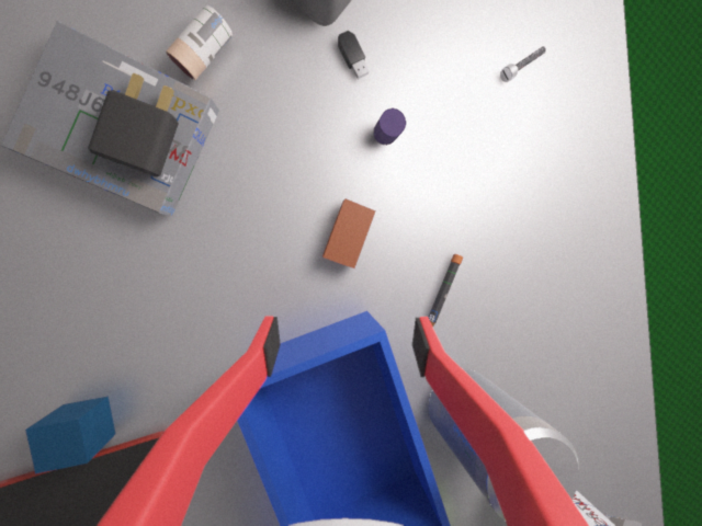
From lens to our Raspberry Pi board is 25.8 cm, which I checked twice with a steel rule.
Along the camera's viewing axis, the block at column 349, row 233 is 27.2 cm out.
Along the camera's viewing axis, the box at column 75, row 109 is 22.8 cm out.
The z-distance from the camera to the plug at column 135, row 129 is 21.8 cm.
